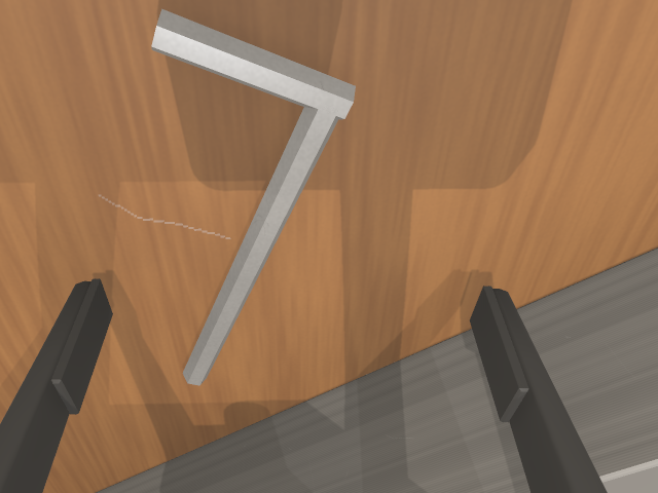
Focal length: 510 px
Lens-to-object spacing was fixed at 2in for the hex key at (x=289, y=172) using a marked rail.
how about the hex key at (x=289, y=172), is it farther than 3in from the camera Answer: No.
